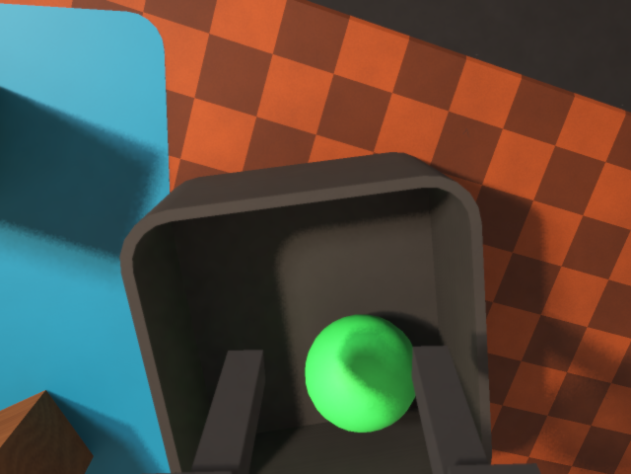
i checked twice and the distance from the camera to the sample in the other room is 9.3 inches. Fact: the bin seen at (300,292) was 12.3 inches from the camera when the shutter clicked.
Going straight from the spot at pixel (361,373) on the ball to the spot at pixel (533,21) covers 42.5 inches.
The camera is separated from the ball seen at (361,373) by 10.4 inches.
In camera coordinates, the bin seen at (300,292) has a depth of 12.3 inches.
